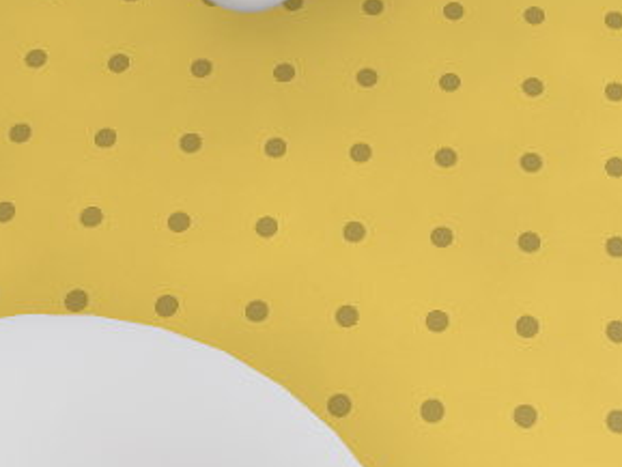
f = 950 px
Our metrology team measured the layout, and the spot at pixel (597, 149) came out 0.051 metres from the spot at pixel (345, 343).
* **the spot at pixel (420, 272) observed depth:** 0.144 metres
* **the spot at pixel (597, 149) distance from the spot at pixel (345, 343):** 0.051 metres
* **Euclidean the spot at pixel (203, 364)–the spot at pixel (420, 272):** 0.037 metres
